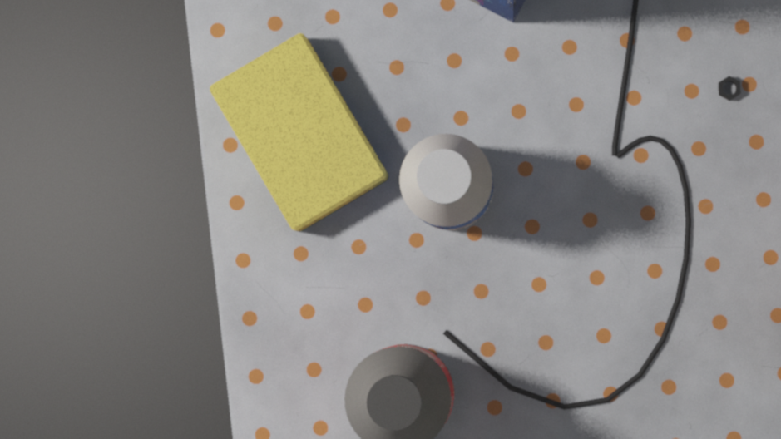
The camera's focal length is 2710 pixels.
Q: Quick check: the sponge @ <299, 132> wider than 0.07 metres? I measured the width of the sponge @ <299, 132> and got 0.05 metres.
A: nope
